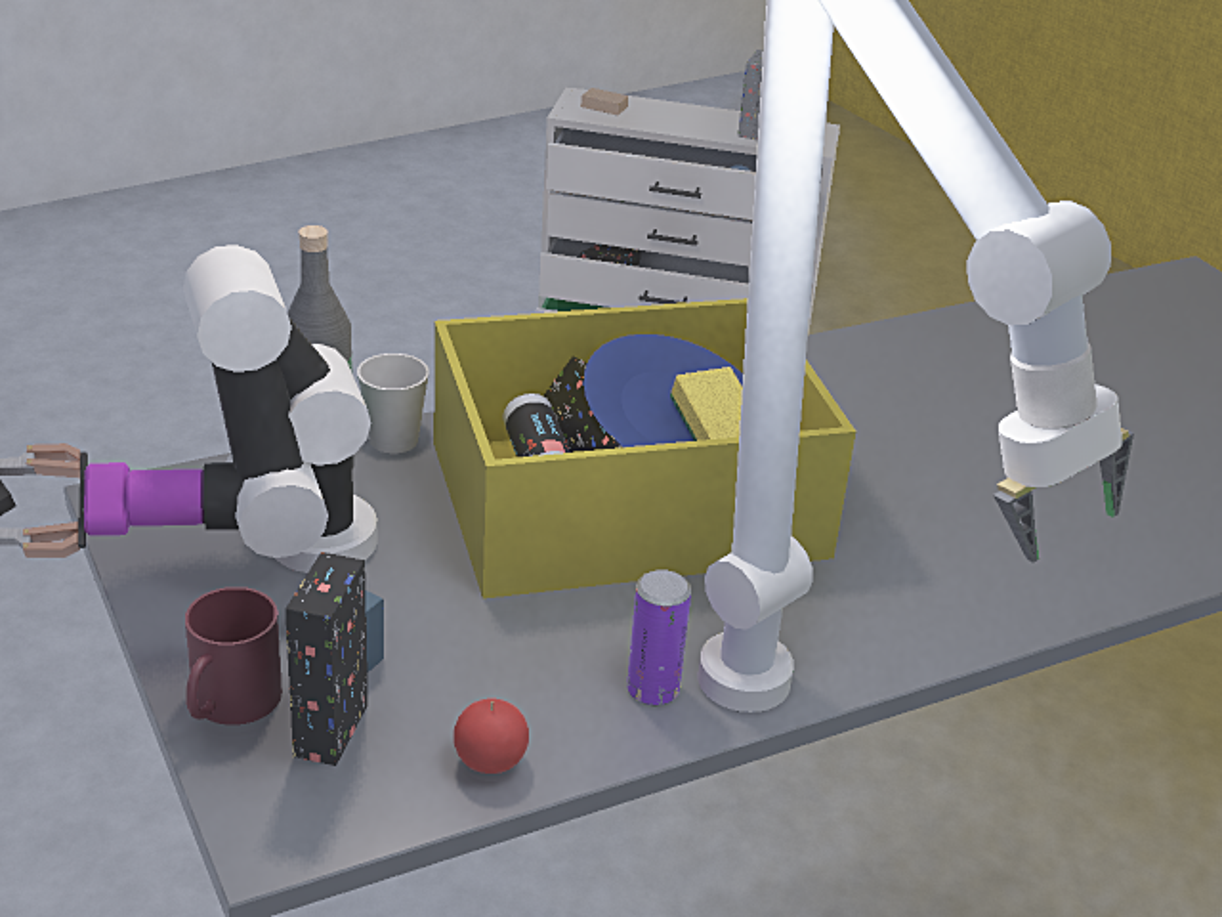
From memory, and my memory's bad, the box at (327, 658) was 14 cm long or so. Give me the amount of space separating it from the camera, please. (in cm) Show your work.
True span: about 19.8 cm
Edge pixels: (324, 553), (328, 763)
Apparent span = sqrt((328 - 324)^2 + (763 - 553)^2) = 210 px
Focal length: about 1670 px
Depth = focal length * true span / apparent span = 1670 * 19.8 / 210 = 157.5 cm
